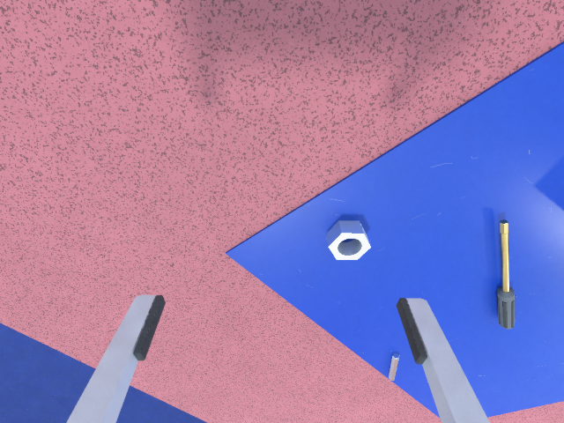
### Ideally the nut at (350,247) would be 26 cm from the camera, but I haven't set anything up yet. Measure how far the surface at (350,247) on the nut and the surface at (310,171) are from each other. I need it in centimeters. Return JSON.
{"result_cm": 6.7}

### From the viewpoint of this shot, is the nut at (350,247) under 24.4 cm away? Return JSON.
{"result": true}

